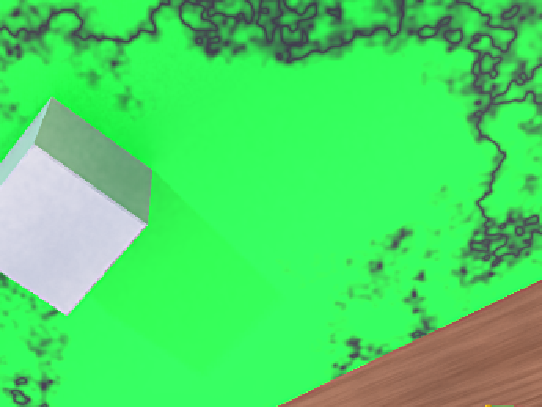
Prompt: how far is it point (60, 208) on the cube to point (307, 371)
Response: Just about 16.4 centimetres.

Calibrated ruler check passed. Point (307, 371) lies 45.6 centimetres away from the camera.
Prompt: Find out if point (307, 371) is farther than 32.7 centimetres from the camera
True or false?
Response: True.

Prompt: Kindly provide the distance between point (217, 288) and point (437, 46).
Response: It comes to 14.1 centimetres.

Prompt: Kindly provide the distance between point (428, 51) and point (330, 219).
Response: I get 8.2 centimetres.

